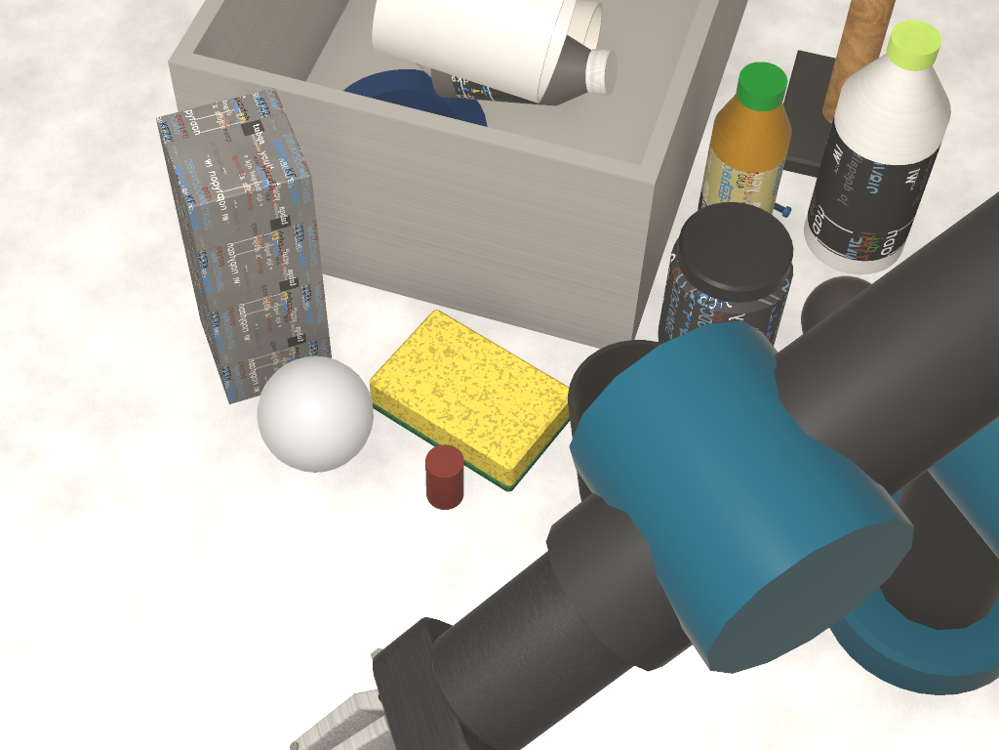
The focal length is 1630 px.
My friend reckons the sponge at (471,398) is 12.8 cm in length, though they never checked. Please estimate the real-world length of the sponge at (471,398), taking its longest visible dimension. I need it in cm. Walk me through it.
Depth ≈ 101.4 cm
Edges: (396, 351), (548, 446)
Size in pixels = √((548 − 396)² + (446 − 351)²) = 179 px
Physical size = depth × size in pixels ÷ focal length = 101.4 × 179 ÷ 1630 = 11.1 cm
